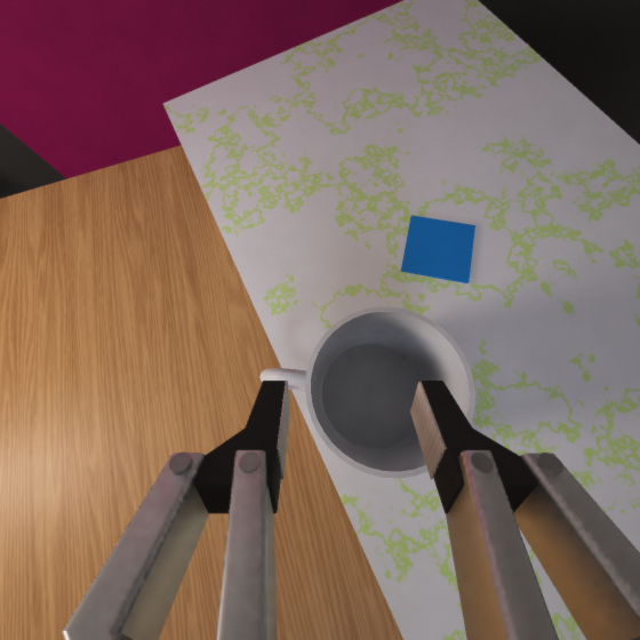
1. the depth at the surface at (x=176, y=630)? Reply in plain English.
Maybe 21.3 cm.
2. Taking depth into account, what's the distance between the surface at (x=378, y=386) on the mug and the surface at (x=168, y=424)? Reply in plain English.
I get 18.4 cm.
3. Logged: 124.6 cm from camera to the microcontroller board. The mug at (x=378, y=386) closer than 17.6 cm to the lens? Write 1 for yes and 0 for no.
0
